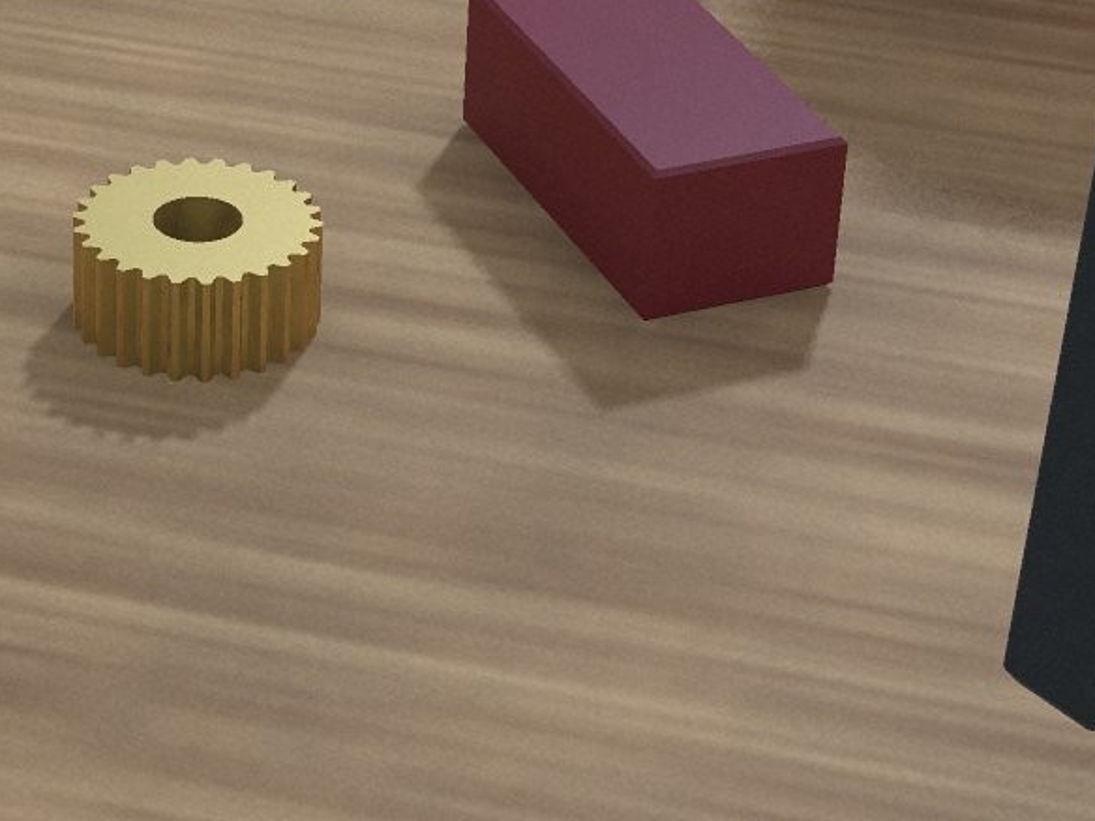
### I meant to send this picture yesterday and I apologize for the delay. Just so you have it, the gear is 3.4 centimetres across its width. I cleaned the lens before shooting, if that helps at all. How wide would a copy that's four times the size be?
13.6 centimetres.

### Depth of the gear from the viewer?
About 52.1 centimetres.

